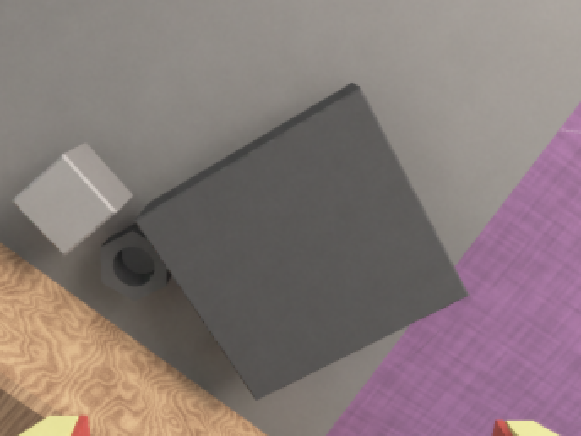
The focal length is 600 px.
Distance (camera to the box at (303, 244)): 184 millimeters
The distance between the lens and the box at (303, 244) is 184 millimeters.
